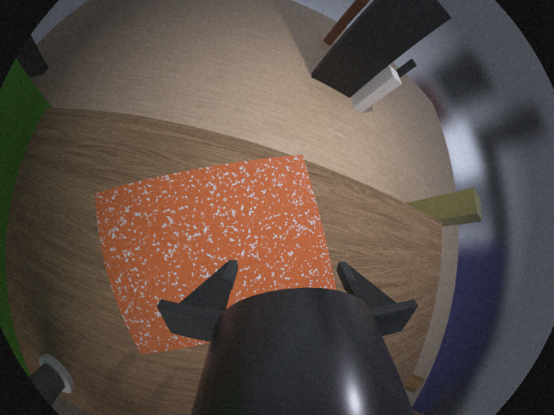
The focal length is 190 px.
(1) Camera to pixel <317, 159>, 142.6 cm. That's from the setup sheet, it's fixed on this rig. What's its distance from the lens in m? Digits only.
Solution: 1.426
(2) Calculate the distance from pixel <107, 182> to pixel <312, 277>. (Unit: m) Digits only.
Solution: 0.346
